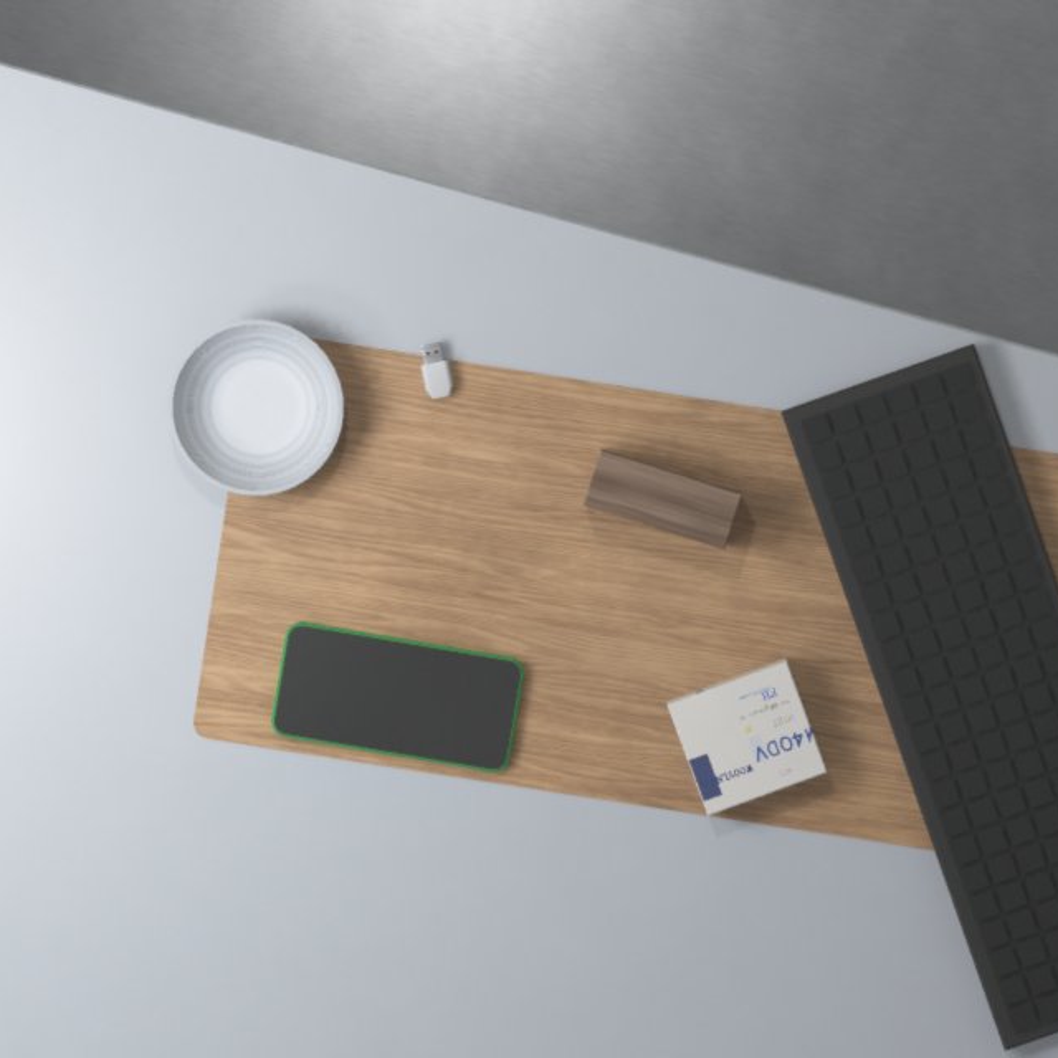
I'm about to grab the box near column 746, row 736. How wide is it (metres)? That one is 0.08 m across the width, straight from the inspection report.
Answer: 0.08
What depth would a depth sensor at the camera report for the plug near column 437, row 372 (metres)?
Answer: 2.75
